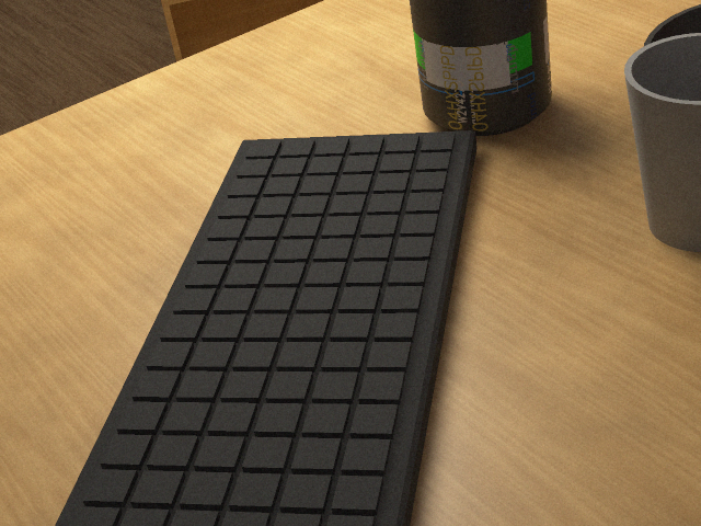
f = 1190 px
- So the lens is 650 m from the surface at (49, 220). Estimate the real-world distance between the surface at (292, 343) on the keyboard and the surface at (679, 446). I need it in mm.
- 161 millimetres
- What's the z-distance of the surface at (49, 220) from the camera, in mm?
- Roughly 646 millimetres. The 650 m figure must have the wrong number or unit.
